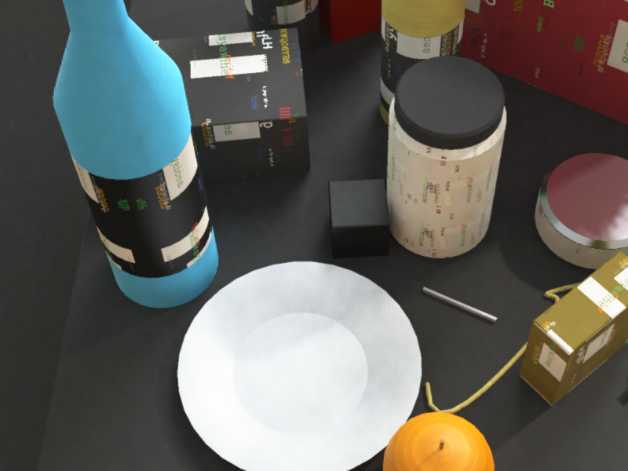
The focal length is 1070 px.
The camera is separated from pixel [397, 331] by 72.7cm.
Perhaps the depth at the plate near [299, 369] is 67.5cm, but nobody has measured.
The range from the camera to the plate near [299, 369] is 72.4cm.
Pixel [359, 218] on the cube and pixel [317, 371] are 11cm apart.
